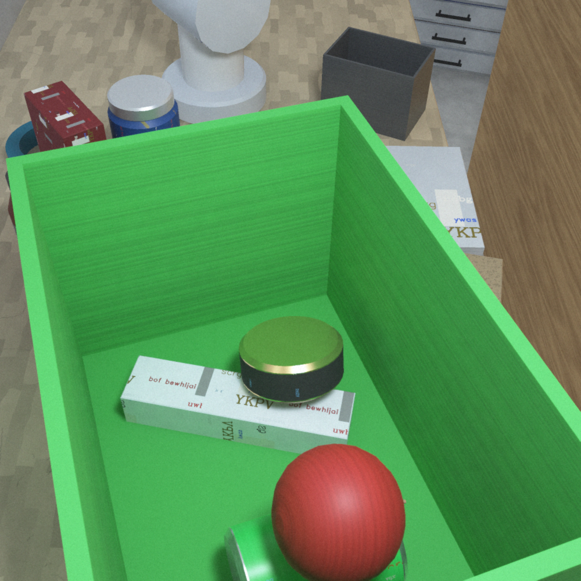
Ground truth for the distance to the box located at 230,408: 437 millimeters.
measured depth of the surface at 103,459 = 442 millimeters
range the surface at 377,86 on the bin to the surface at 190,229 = 280 millimeters
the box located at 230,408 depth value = 437 millimeters
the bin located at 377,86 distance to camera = 647 millimeters
